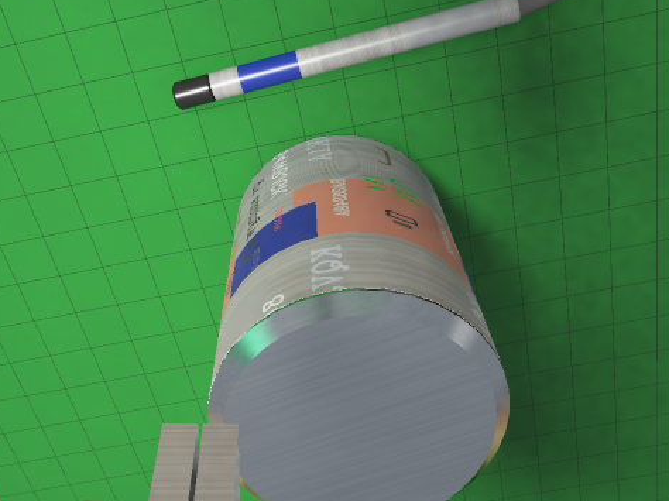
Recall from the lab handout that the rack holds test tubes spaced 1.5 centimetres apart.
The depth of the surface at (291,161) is 25.1 centimetres.
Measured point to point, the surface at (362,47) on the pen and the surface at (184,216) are 8.9 centimetres apart.
